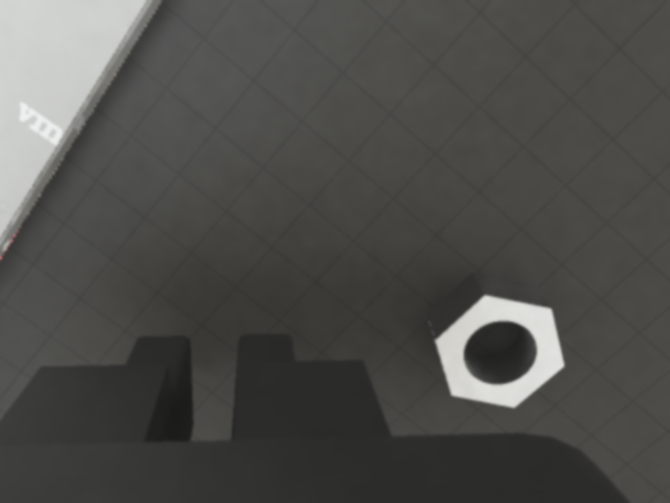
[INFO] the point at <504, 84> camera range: 15.2 cm
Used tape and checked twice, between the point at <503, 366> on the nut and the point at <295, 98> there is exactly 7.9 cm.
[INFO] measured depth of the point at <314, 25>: 14.6 cm
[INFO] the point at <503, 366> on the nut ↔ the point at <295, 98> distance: 7.9 cm
